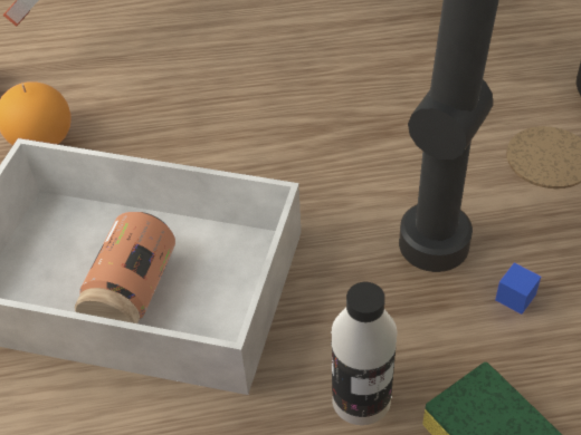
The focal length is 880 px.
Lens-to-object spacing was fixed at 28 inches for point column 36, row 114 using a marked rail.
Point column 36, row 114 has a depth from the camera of 28 inches.
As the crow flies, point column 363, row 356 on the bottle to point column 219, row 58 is 16.1 inches.
